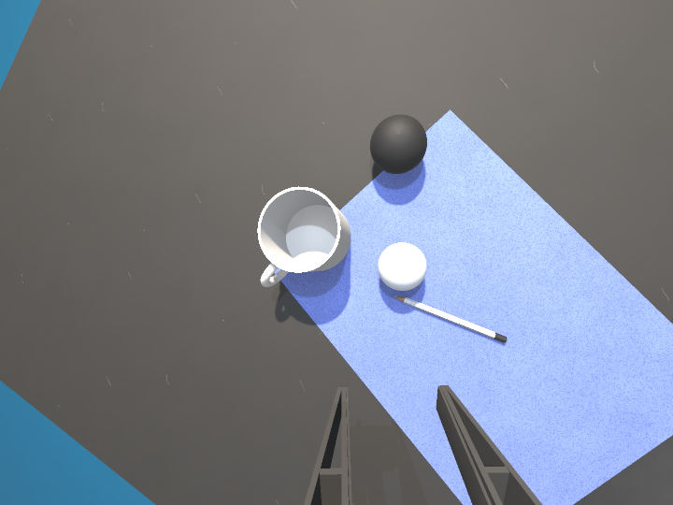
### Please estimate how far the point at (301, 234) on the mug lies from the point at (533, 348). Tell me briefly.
Just about 31.4 cm.

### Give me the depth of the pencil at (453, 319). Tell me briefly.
36.1 cm, roughly.

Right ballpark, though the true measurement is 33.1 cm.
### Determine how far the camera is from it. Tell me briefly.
It's 33.1 cm away.

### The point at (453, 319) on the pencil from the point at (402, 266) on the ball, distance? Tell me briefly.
9.3 cm

